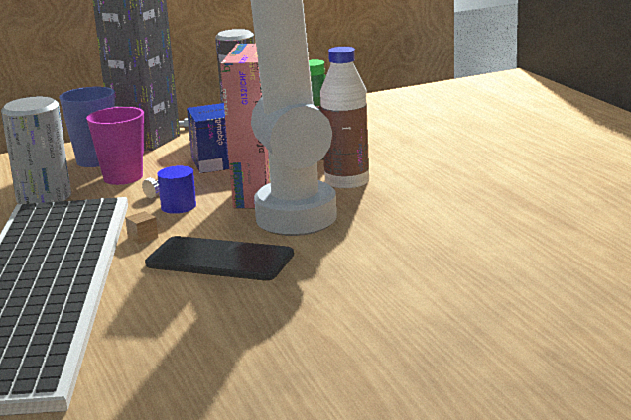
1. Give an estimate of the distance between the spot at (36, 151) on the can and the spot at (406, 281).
Approx. 48 cm.
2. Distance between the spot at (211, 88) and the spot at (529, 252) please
Approx. 87 cm.
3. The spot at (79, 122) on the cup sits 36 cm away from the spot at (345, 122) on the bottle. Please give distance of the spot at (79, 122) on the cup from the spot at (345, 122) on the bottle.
36 cm.
